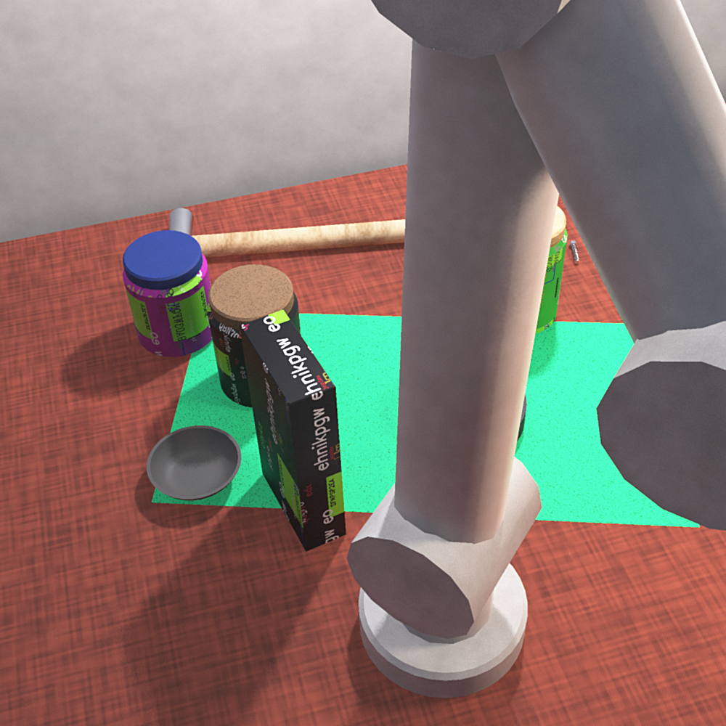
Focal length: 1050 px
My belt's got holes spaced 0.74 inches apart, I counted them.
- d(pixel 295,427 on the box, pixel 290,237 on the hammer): 16.3 inches
